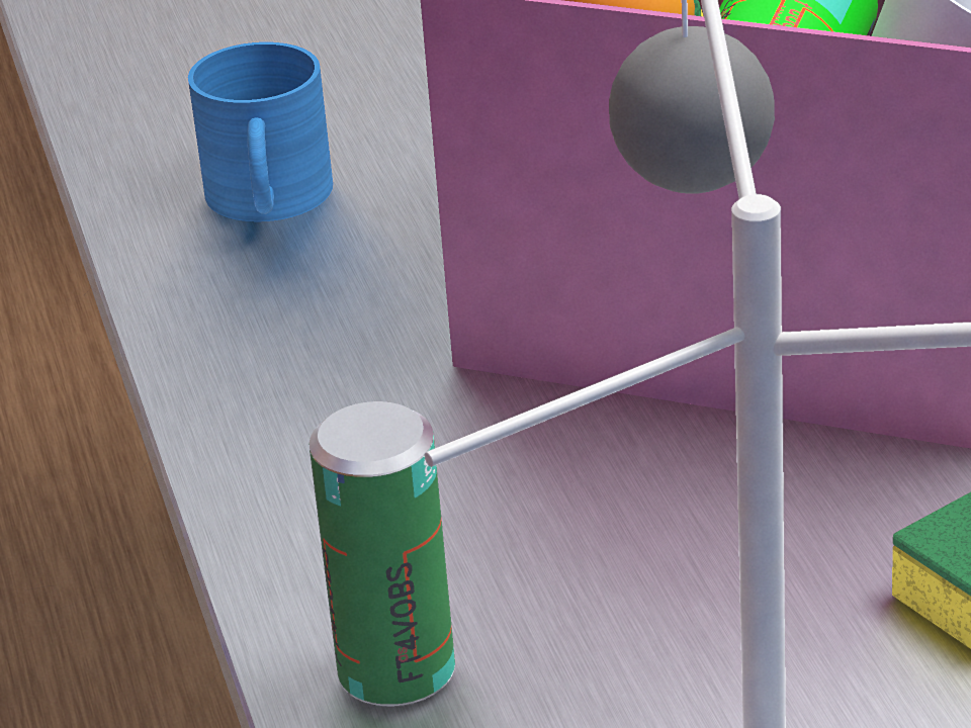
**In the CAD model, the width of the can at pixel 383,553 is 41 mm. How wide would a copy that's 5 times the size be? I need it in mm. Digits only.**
205

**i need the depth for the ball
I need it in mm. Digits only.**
859

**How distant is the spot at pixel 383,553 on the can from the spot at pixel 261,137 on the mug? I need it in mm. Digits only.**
345

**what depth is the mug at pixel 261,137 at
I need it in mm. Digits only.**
1232

